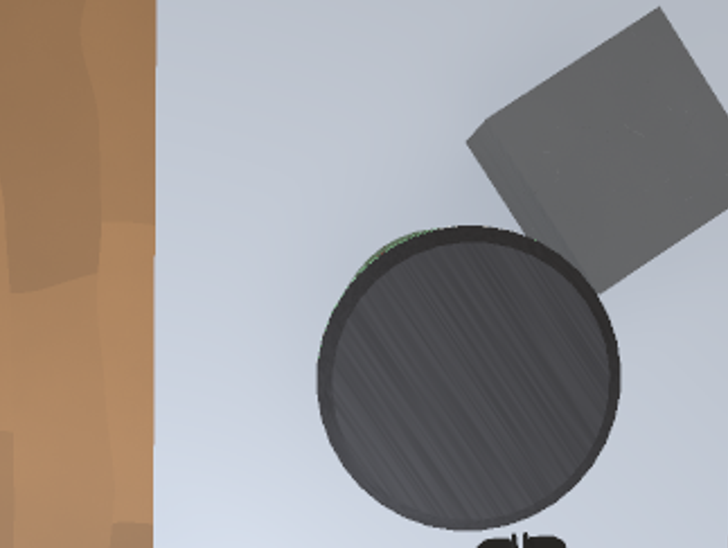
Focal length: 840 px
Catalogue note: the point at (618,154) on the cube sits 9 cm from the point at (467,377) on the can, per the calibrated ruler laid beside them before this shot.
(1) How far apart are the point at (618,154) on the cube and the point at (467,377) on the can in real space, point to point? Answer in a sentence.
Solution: I get 9 cm.
